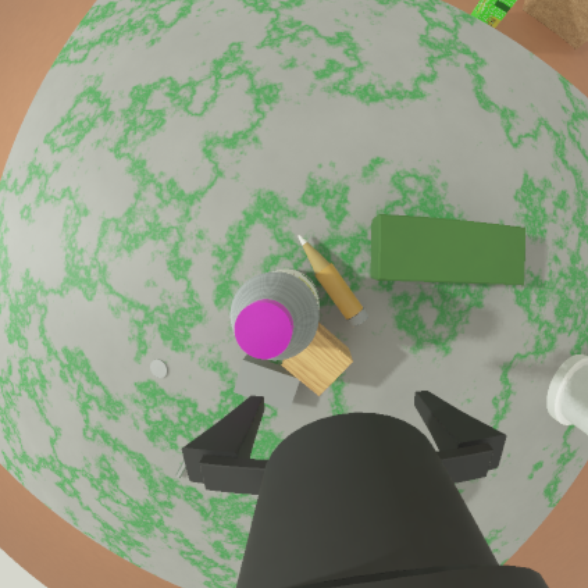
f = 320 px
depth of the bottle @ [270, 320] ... 6.3 in
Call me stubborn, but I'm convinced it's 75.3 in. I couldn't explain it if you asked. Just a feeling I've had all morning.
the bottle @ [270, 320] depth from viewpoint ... 6.3 in
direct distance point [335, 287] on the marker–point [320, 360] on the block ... 2.5 in
